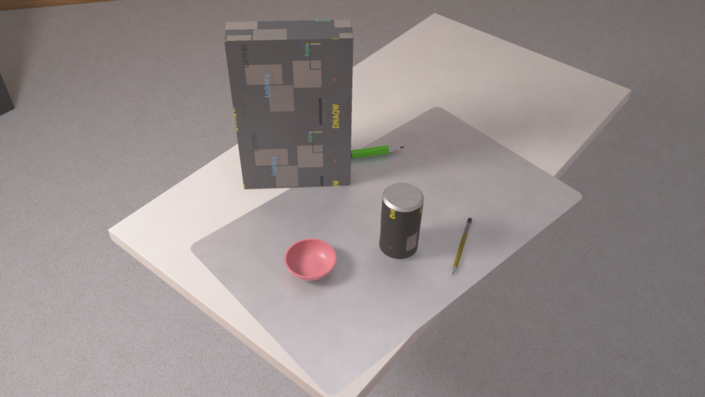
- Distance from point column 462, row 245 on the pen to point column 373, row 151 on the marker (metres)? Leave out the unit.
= 0.279
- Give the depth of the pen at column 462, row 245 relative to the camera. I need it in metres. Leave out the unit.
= 1.121
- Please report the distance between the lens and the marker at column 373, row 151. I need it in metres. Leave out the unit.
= 1.286
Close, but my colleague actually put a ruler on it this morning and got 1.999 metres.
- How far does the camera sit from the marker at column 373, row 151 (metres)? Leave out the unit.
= 1.999
